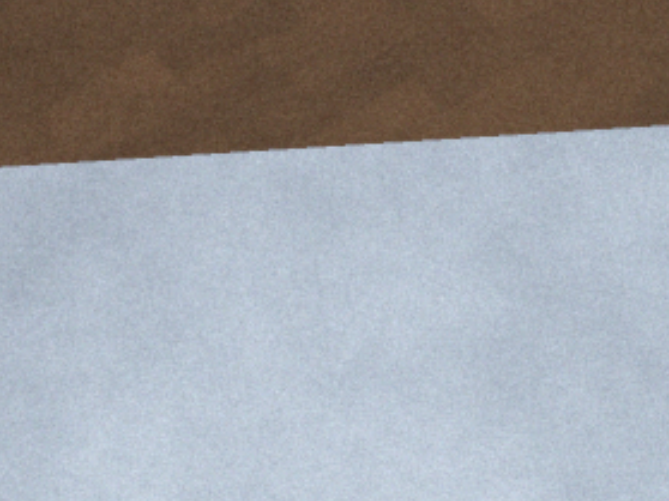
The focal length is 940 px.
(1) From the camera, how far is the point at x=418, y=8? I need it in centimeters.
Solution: 27.6 centimeters
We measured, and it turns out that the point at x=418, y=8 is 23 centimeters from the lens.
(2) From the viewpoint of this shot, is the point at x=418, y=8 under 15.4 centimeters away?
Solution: no
